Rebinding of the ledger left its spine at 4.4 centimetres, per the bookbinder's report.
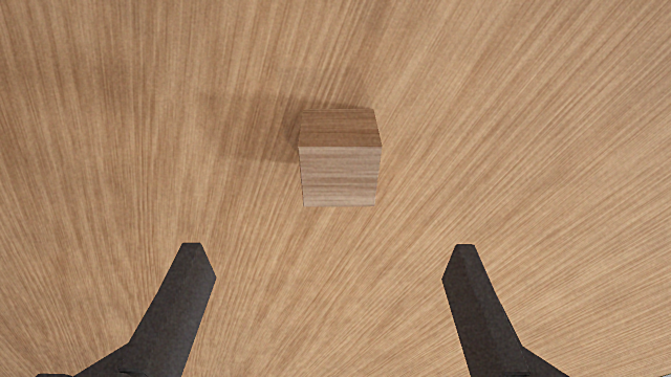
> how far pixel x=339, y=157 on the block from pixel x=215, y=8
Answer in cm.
9 centimetres
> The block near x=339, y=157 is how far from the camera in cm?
14.7 centimetres
